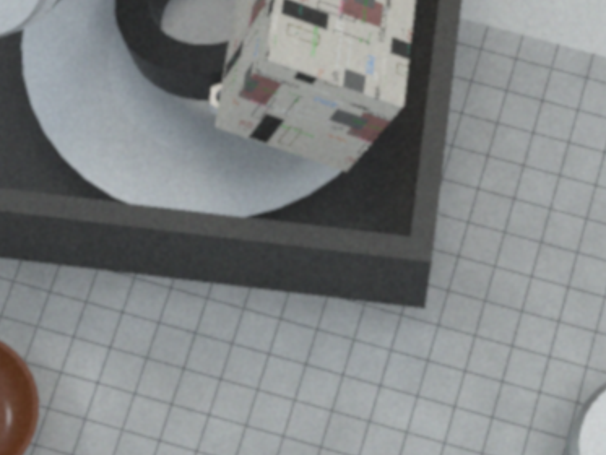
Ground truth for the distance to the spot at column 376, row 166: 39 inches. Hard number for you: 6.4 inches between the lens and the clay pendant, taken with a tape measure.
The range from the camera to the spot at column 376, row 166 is 39 inches.
